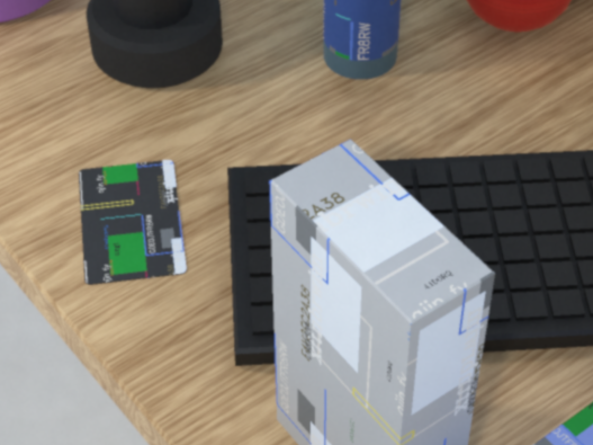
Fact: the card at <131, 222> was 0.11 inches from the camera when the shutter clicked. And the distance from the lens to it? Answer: It looks closer to 29.4 inches, so I'd double-check that 0.11 inches.
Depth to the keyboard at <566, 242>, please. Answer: Roughly 28.1 inches.
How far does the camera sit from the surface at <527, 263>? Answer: Its depth is about 27.9 inches.
